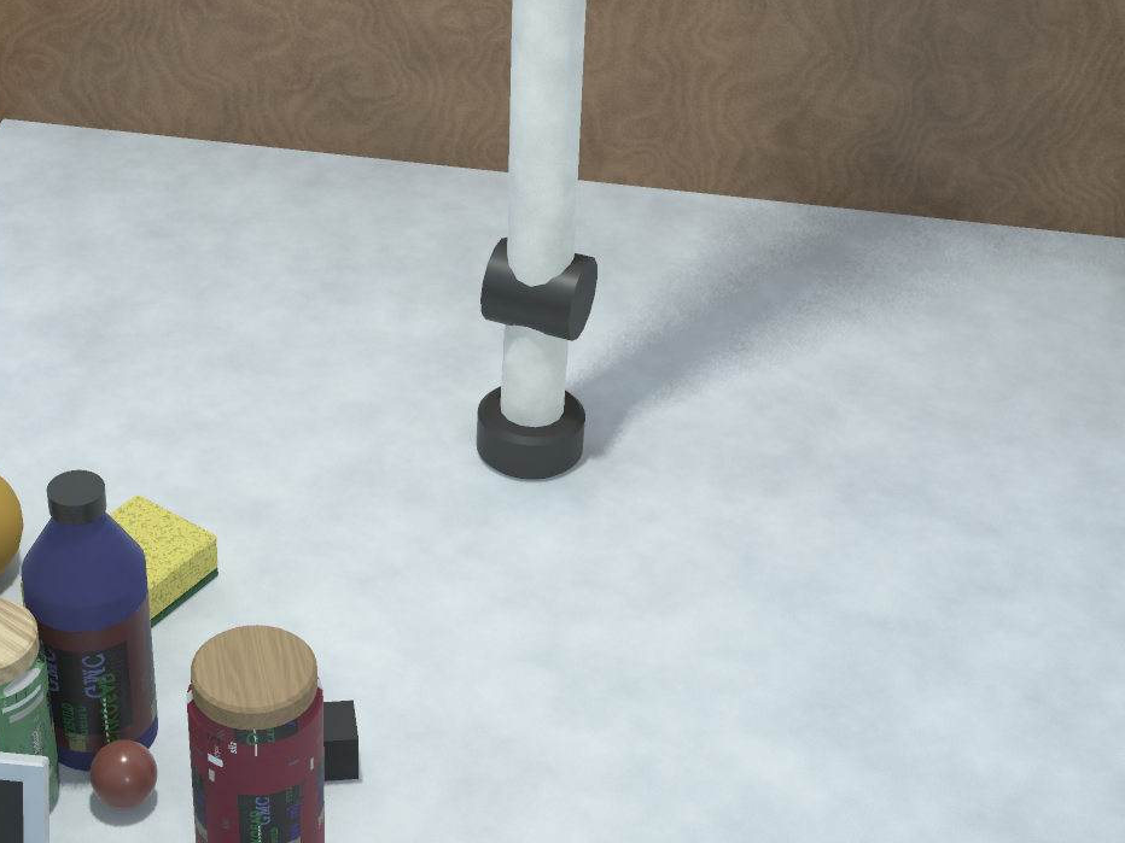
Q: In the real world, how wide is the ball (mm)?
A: The ball has a width of 36 millimeters.
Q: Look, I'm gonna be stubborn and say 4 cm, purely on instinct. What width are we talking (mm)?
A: The ball measures 36 millimeters across.
